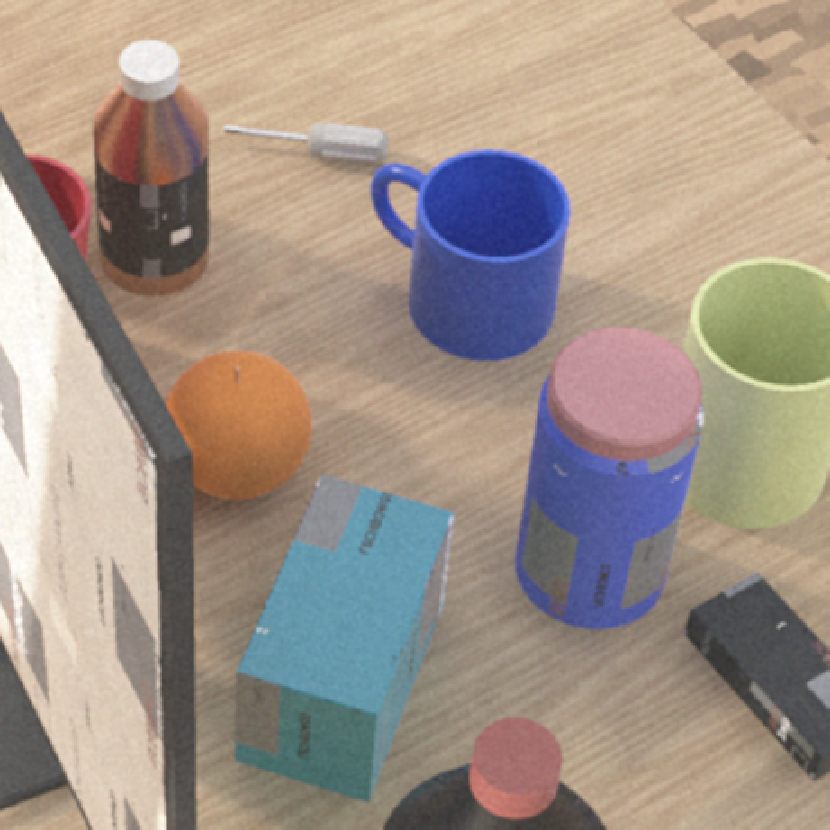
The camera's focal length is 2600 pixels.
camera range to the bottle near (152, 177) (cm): 133.8
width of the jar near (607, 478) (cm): 7.3
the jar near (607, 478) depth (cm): 117.7
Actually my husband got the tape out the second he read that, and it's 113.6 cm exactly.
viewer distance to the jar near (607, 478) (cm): 113.6
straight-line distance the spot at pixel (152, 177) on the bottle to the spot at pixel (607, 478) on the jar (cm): 29.5
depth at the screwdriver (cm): 141
